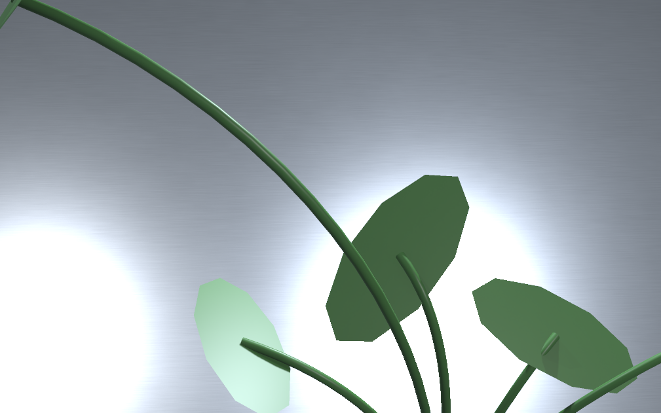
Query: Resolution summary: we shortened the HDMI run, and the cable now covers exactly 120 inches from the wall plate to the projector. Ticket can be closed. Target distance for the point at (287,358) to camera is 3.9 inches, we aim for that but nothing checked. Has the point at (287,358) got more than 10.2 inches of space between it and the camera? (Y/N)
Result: Y.
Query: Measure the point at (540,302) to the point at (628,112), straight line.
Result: My estimate is 19.7 inches.
